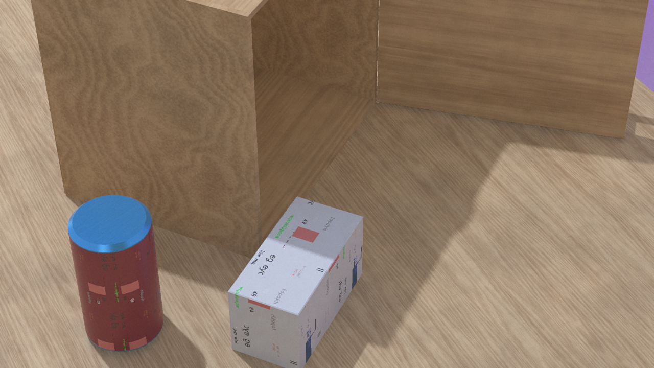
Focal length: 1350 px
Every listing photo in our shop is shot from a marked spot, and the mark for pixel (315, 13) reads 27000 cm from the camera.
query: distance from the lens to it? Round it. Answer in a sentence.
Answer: It looks closer to 133 cm, so I'd double-check that 27000 cm.
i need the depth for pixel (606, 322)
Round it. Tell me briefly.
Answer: Approximately 115 cm.
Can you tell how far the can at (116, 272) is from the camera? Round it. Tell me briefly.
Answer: Estimated at 106 cm.
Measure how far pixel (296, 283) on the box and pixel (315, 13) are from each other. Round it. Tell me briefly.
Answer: Just about 35 cm.
